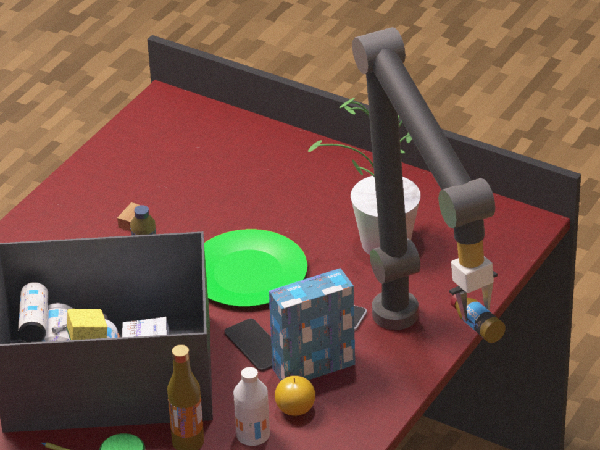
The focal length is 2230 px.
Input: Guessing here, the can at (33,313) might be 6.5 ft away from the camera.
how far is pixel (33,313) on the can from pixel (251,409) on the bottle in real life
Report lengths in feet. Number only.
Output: 1.6
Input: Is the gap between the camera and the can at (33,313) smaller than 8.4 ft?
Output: no
